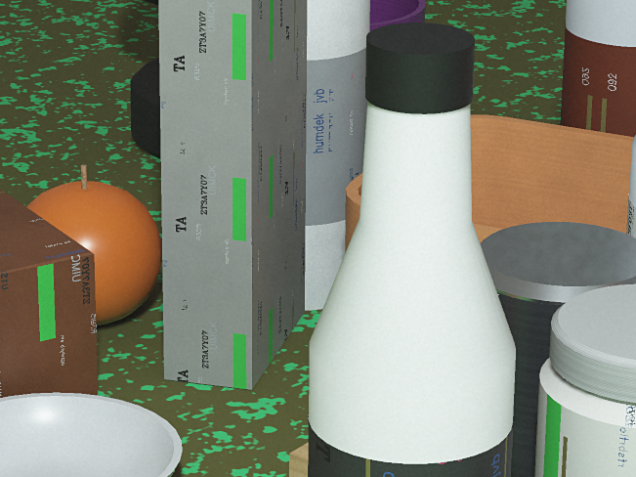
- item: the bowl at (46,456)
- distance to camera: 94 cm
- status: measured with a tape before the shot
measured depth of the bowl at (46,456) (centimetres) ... 94
